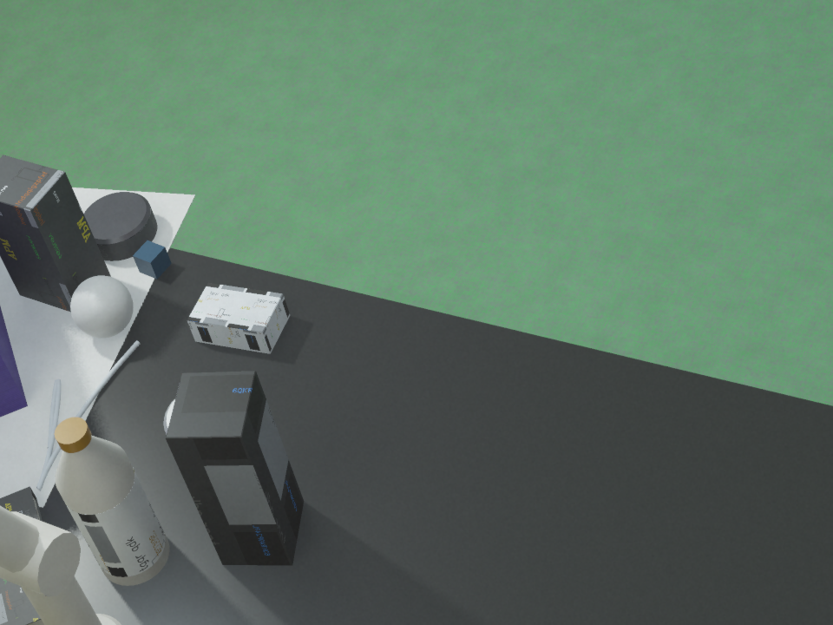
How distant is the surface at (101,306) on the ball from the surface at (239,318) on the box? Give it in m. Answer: 0.15
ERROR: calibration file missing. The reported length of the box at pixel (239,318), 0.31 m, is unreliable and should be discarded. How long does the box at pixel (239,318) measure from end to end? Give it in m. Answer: 0.1
